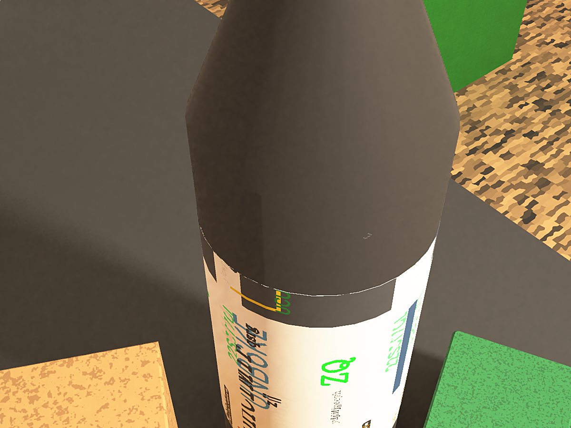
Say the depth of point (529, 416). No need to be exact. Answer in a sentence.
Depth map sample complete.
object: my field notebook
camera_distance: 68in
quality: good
That's 12in.
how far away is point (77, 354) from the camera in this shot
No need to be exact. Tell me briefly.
14in, roughly.
